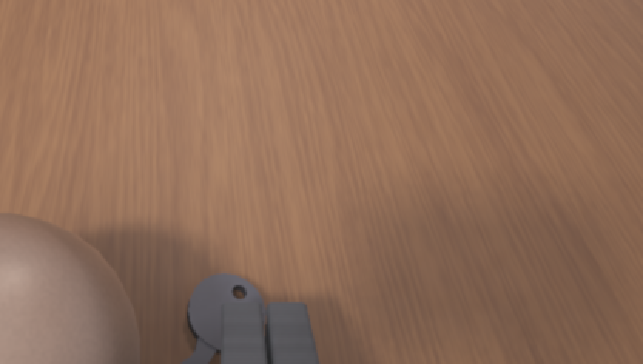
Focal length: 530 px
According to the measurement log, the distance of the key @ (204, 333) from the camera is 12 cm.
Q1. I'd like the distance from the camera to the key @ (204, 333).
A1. 12 cm

